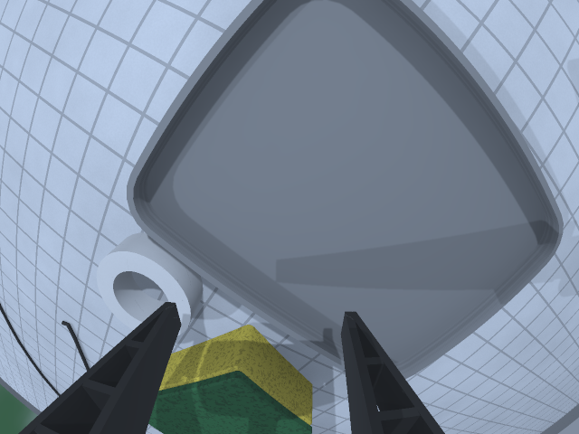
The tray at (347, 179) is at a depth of 4.4 in.
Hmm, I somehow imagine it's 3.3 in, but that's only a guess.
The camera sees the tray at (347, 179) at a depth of 4.4 in.
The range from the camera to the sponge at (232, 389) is 4.5 in.
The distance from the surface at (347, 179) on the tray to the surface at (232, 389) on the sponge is 4.1 in.
